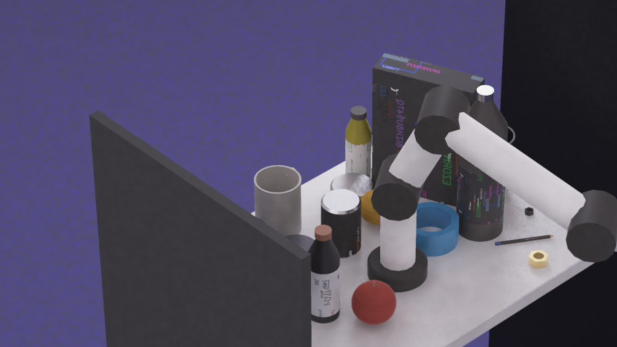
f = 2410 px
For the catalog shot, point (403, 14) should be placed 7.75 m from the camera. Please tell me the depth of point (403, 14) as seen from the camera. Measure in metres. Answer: approx. 6.62 m
